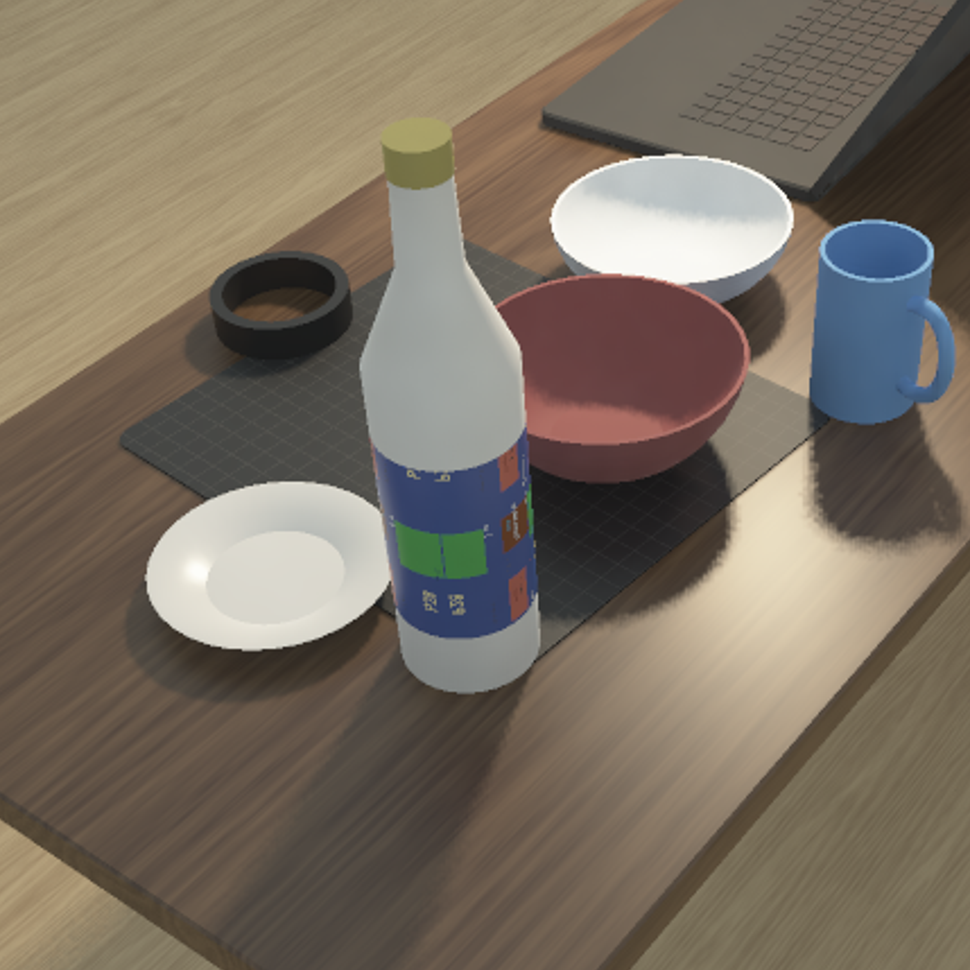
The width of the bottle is 7.3 centimetres.
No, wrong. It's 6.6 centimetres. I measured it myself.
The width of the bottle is 6.6 centimetres.
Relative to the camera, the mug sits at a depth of 92.3 centimetres.
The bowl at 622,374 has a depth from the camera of 99.3 centimetres.
